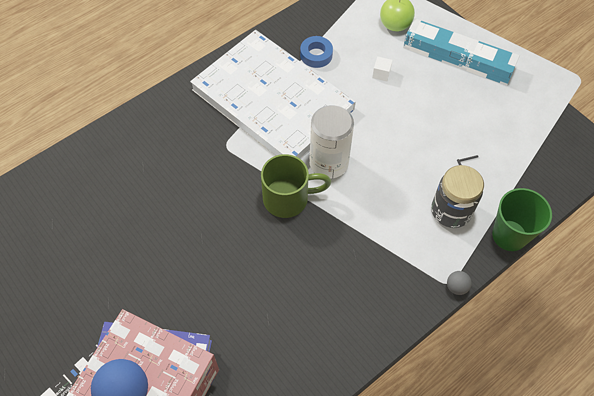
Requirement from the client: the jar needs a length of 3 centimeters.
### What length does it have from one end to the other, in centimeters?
Approximately 10.5cm.

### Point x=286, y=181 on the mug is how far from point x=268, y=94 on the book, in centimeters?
Approximately 16.7cm.

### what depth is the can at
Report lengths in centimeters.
Approximately 102.8cm.

